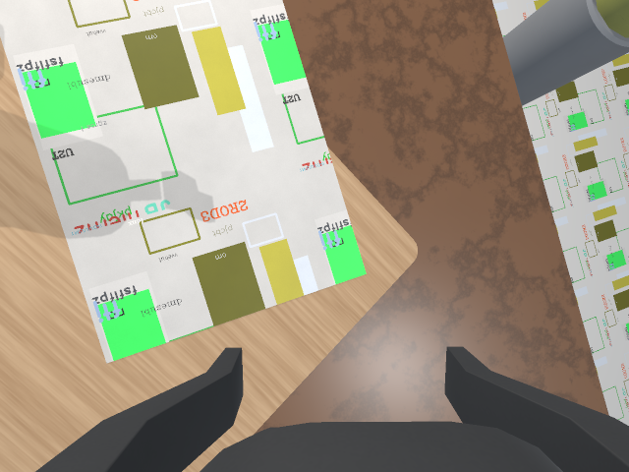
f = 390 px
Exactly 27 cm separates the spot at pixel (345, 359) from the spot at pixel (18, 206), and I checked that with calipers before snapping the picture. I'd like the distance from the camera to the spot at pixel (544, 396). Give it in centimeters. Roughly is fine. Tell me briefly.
Depth: 10 cm.

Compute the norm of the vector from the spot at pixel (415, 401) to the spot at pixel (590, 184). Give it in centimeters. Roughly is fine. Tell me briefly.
128 cm

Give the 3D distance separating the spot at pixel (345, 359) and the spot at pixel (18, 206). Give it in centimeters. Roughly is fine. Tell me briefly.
Straight line: 27 cm.

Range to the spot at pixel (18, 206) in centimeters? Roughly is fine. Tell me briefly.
That's 28 cm.

